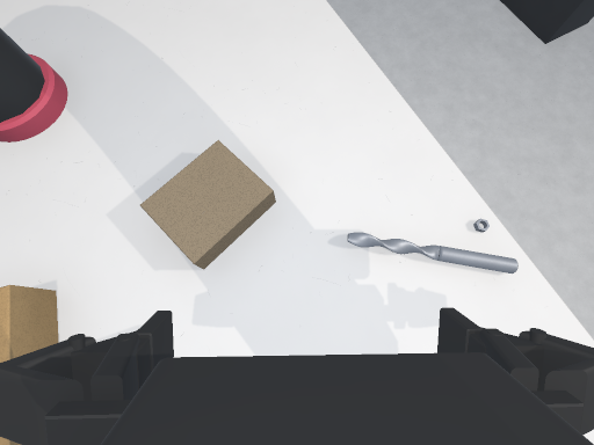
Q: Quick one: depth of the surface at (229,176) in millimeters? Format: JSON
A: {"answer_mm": 247}
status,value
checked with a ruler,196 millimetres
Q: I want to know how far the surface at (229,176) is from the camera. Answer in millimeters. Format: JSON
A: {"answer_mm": 196}
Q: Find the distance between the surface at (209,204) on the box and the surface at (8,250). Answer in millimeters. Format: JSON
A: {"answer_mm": 142}
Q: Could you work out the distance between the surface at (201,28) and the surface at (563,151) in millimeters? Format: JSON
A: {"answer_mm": 1179}
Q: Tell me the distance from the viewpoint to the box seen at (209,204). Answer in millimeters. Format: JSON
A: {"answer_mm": 190}
